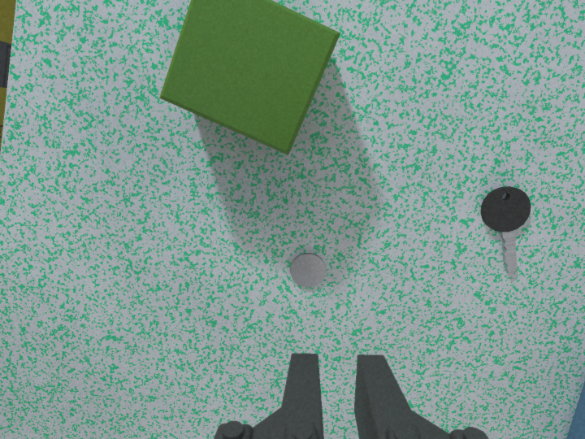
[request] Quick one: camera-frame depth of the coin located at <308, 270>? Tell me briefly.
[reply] The depth of the coin located at <308, 270> is 20.2 centimeters.
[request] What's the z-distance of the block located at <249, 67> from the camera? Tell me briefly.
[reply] The block located at <249, 67> sits 14 centimeters from the camera.
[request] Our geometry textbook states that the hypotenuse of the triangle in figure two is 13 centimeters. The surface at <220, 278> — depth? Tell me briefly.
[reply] The surface at <220, 278> sits 20.7 centimeters from the camera.
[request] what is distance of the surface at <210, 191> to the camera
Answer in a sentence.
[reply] The camera is separated from the surface at <210, 191> by 19.5 centimeters.
